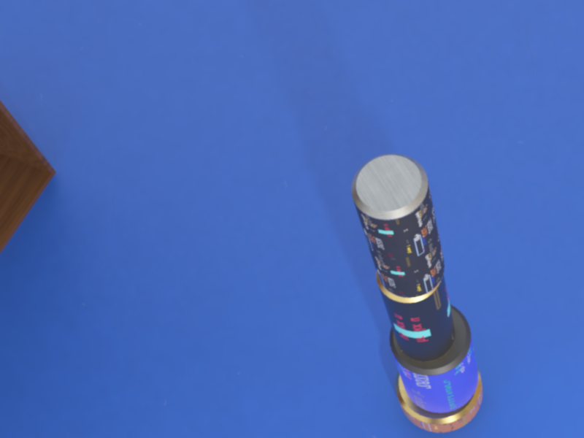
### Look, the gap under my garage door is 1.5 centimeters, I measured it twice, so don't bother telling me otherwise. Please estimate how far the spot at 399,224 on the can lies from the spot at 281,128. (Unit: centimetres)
57.9

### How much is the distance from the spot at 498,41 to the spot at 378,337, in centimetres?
41

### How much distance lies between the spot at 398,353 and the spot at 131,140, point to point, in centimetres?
52.8

